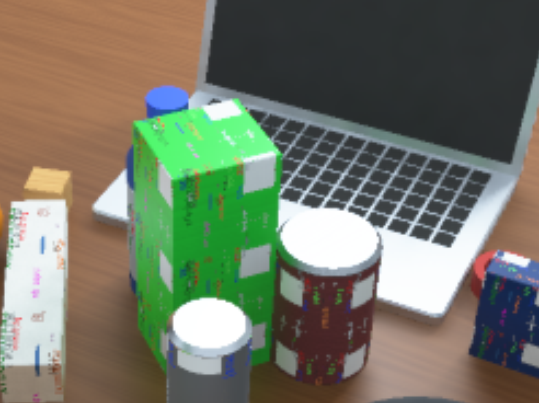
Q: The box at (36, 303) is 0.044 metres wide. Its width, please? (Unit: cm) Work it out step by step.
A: True span = 4.4 cm (from the question)
So the width is 4.4 cm.
